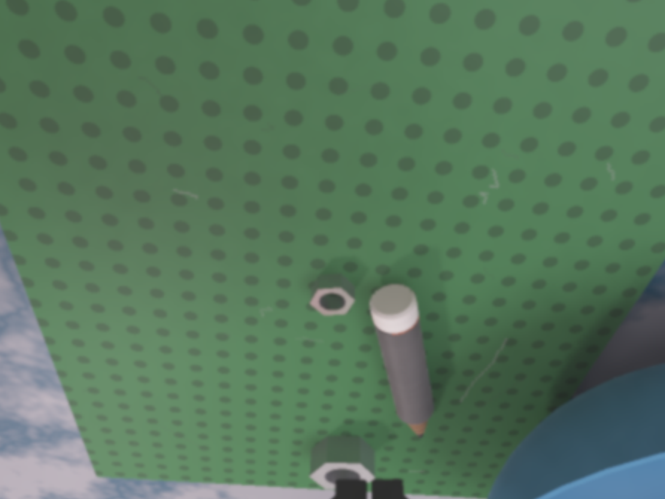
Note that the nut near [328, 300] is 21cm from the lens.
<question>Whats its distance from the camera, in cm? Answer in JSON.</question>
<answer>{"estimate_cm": 21}</answer>
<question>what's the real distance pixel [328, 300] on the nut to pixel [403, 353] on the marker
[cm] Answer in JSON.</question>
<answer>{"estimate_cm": 3.1}</answer>
